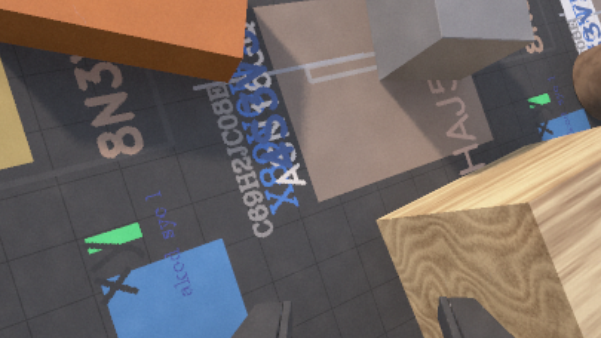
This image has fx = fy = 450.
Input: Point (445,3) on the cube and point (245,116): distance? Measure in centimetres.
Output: 7.6 centimetres.
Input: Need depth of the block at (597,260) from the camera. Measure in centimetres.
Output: 10.3 centimetres.
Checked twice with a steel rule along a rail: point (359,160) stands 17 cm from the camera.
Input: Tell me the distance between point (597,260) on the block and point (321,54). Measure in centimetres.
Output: 11.4 centimetres.
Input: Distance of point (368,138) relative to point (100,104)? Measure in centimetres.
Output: 9.2 centimetres.
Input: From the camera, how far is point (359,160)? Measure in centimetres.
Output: 17 centimetres.
